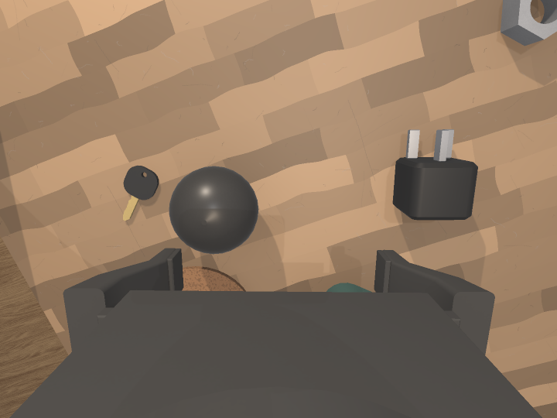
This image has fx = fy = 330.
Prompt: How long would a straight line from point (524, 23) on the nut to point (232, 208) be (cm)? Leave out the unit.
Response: 20.3

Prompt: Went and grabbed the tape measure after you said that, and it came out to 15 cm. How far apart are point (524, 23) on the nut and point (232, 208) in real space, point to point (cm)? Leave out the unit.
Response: 15

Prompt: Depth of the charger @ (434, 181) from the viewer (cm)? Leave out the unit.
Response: 14.4

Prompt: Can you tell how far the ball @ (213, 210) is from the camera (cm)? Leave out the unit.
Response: 13.9

